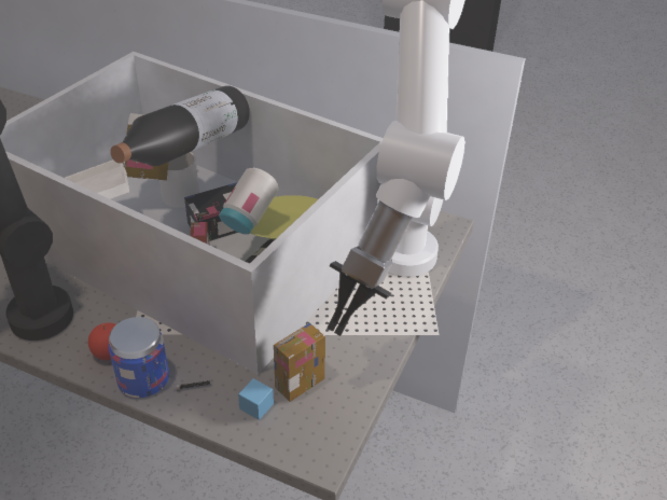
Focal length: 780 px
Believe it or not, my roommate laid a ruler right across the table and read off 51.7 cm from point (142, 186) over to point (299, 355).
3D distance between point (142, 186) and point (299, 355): 51.7 cm
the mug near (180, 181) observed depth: 122.4 cm
